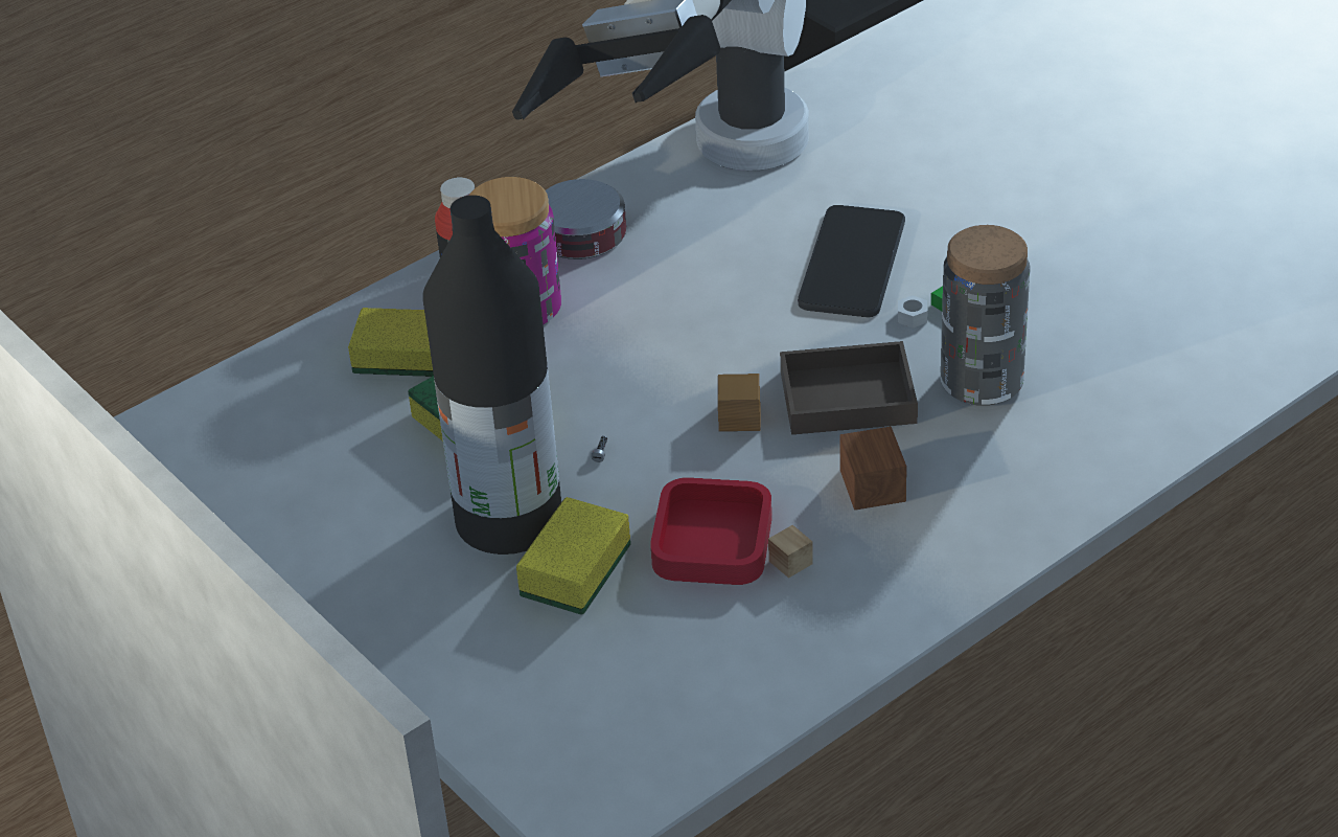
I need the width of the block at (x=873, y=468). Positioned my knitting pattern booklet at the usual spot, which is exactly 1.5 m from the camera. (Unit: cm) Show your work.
Distance from the camera ~ 201.2 cm
Opposite edges: (842, 473), (905, 462)
Span in pixels = sqrt((905 - 842)**2 + (473 - 462)**2) = 64 px
Focal length ~ 2510 px
Real span = distance from the camera * span in pixels / focal length = 201.2 * 64 / 2510 = 5.1 cm
